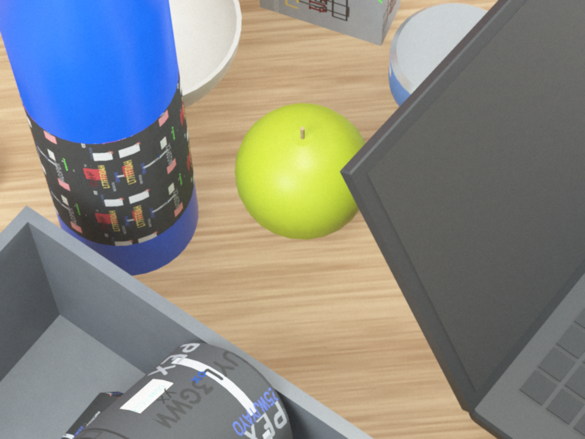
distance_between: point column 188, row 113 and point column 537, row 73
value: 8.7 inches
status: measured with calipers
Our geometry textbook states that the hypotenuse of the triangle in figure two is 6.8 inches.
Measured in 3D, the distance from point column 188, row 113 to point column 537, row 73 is 8.7 inches.
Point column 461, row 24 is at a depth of 33.3 inches.
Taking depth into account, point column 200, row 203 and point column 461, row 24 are 6.9 inches apart.
